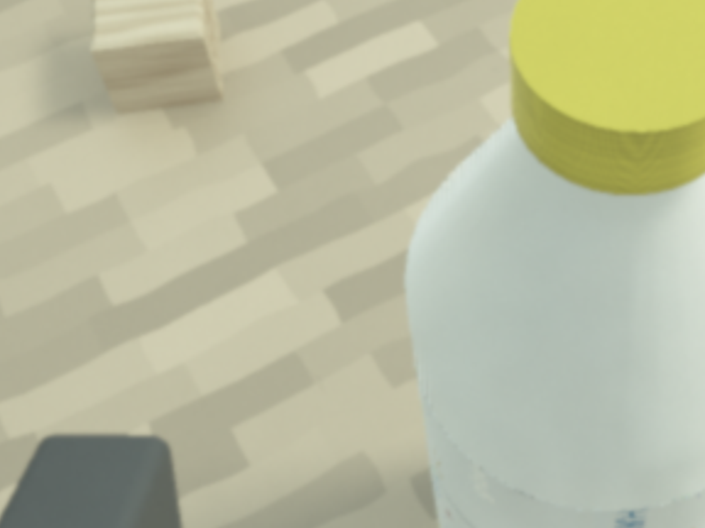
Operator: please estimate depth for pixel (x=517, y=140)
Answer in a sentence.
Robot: Pixel (x=517, y=140) has a depth from the camera of 0.174 metres.
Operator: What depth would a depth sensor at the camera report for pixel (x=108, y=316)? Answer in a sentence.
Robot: The distance from the camera to pixel (x=108, y=316) is 0.359 metres.
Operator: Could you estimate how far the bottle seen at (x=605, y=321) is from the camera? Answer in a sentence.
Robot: The distance between the lens and the bottle seen at (x=605, y=321) is 0.172 metres.
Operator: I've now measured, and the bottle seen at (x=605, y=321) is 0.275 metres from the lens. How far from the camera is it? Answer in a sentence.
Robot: The distance from the camera to the bottle seen at (x=605, y=321) is 0.275 metres.
